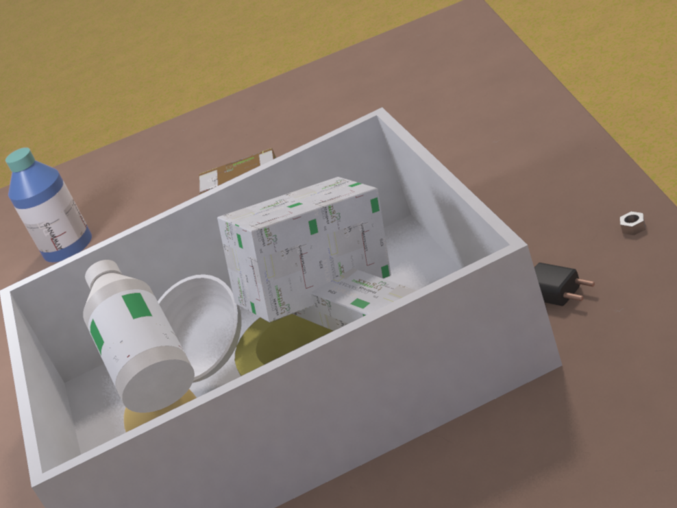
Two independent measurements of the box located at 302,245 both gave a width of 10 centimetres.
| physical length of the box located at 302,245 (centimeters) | 15.9 |
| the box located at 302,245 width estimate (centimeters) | 10 |
